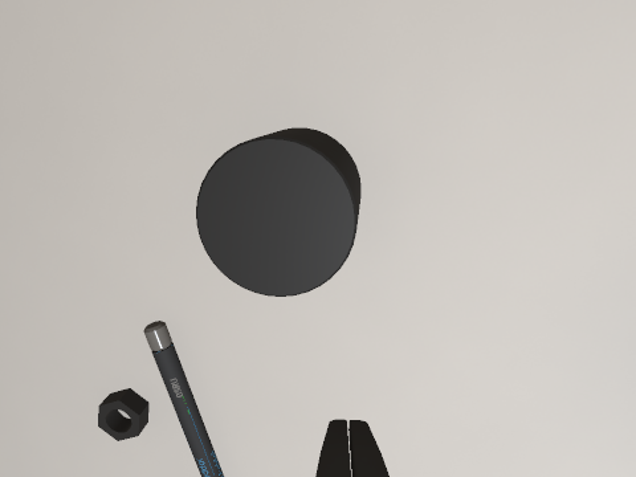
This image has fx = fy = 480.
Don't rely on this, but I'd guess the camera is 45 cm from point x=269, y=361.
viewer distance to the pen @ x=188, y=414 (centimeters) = 16.9
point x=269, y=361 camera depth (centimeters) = 16.8
